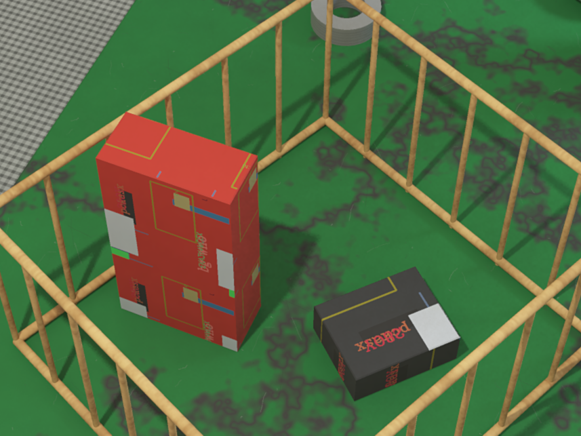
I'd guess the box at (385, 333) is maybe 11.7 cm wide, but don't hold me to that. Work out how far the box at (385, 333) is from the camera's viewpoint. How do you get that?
Real size ≈ 8.4 cm
Edges: (329, 355), (441, 308)
Apparent size = sqrt((441 - 329)^2 + (355 - 308)^2) = 121 px
Focal length ≈ 1370 px
Depth = focal length * real size / apparent size = 1370 * 8.4 / 121 = 95.1 cm
